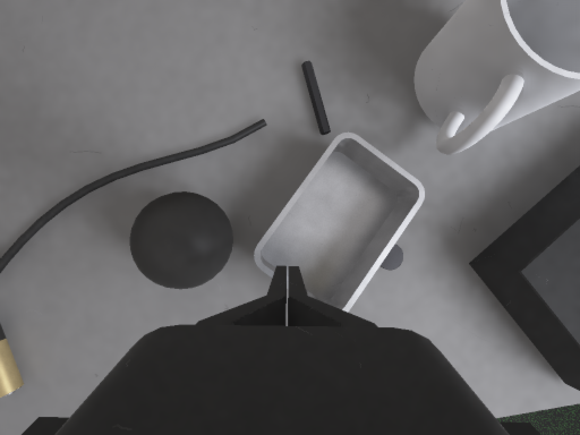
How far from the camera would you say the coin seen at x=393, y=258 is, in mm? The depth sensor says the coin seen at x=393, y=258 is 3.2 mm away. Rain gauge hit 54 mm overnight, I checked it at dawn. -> 3.2 mm can't be right. It looks like about 207 mm.
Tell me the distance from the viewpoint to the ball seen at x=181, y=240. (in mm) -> 145 mm
